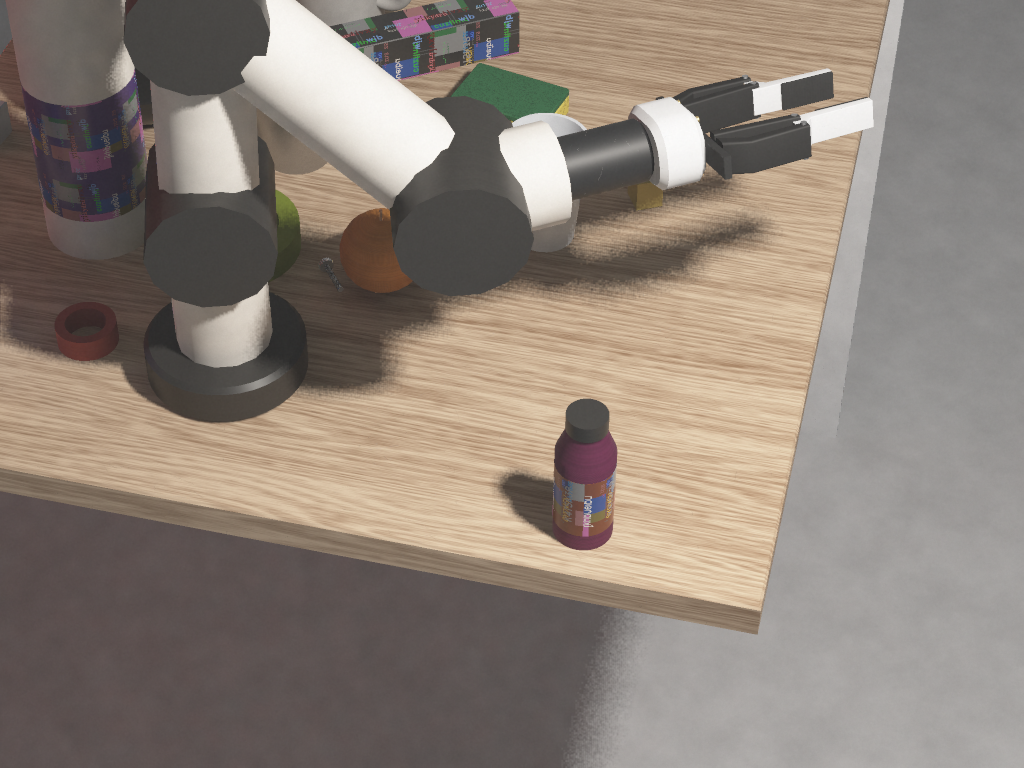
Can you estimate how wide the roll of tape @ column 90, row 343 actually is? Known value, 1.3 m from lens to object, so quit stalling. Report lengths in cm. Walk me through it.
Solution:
Depth = 130.0 cm (your figure)
Endpoints: (56, 336), (117, 326)
Size in the image = √((117 − 56)² + (336 − 326)²) = 62 px
Focal length ≈ 2200 px
True size = depth × size in the image ÷ focal length = 130.0 × 62 ÷ 2200 = 3.7 cm
